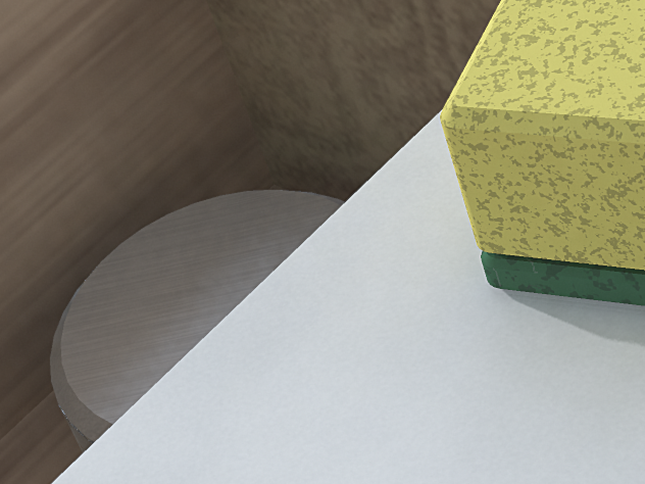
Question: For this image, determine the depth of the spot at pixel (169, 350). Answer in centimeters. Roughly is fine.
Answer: 49 centimeters from the camera.

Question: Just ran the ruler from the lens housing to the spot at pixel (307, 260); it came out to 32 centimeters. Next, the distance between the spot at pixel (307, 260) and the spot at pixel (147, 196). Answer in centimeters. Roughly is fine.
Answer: It comes to 23 centimeters.

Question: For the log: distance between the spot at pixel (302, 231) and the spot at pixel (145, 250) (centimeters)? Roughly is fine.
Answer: 4 centimeters

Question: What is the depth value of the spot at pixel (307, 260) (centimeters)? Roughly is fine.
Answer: The depth is 32 centimeters.

